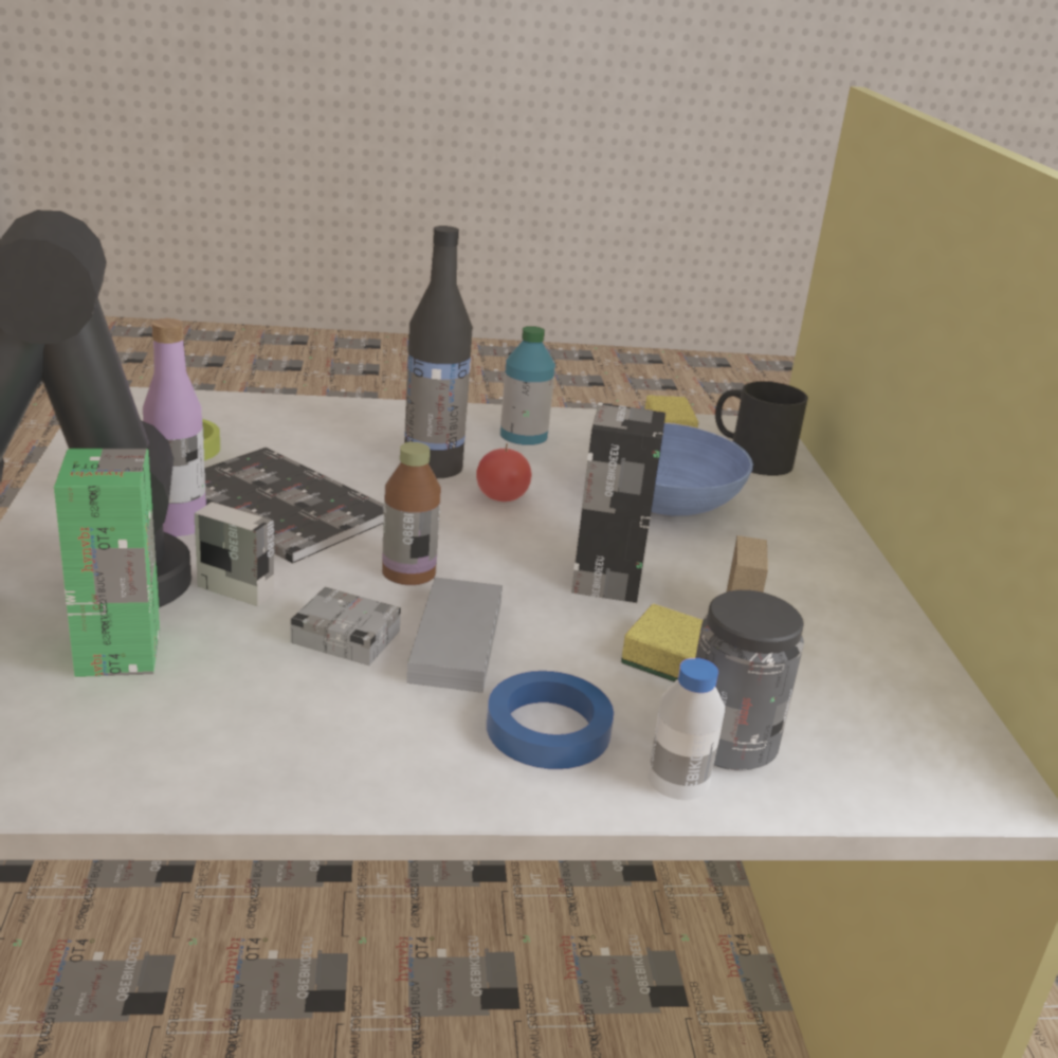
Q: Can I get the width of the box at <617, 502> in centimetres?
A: approx. 6.9 cm
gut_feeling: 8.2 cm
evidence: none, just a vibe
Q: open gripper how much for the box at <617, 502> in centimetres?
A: approx. 6.9 cm
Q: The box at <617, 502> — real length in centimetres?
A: approx. 20.1 cm
